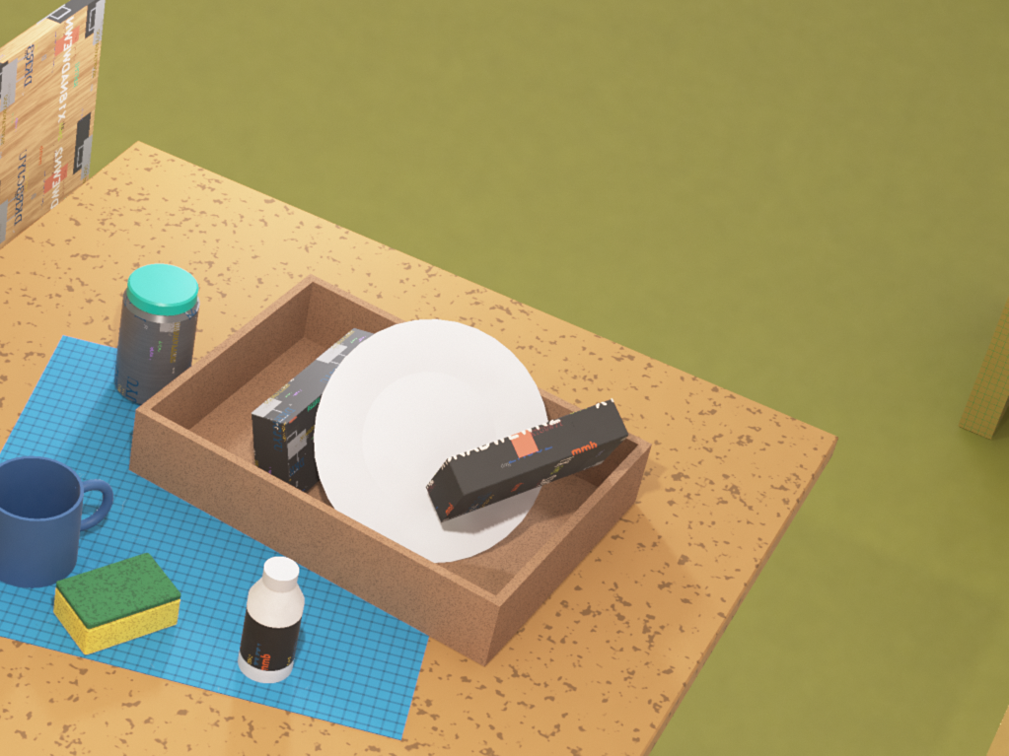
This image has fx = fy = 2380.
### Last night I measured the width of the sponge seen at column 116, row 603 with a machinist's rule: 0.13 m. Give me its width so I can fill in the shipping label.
0.13 m

